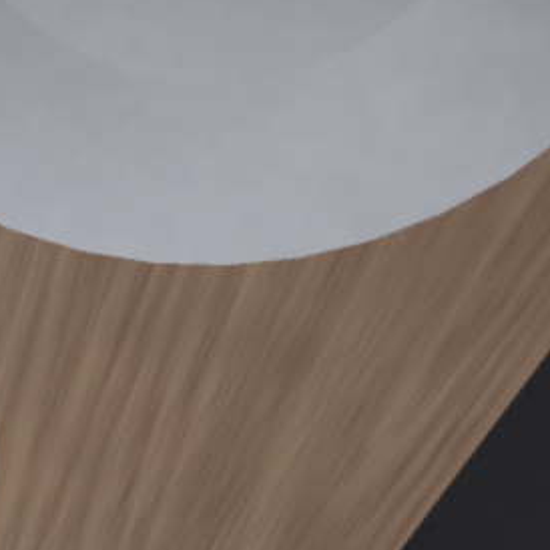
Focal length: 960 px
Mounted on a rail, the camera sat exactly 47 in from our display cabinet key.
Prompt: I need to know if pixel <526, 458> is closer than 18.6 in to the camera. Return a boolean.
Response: false

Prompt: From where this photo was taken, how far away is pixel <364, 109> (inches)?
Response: roughly 9.3 in

